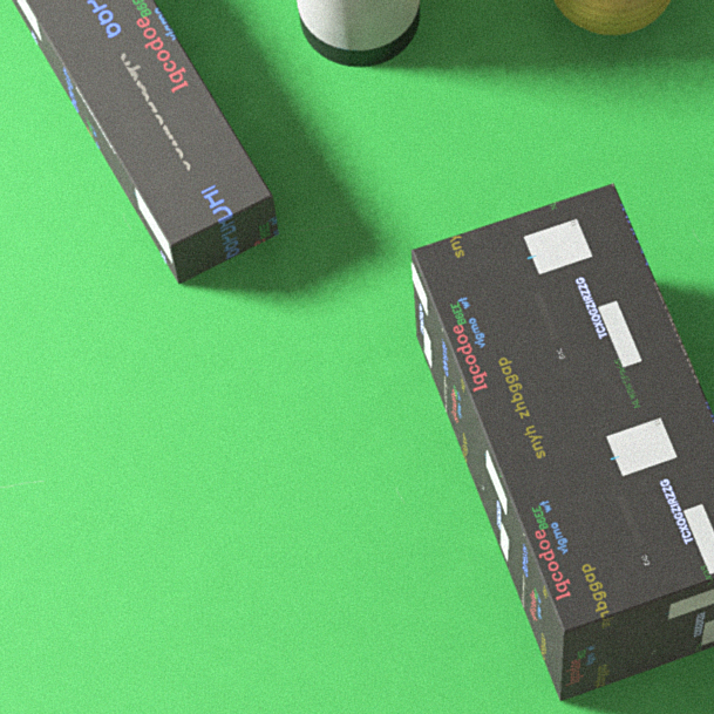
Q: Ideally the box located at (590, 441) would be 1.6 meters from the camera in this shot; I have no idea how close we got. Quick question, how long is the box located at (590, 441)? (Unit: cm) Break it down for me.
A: Distance ~ 126.4 cm
Endpoints: (505, 219), (678, 659)
Apparent size = sqrt((678 - 505)**2 + (659 - 219)**2) = 473 px
Focal length ~ 3240 px
Actual size = distance * apparent size / focal length = 126.4 * 473 / 3240 = 18.5 cm
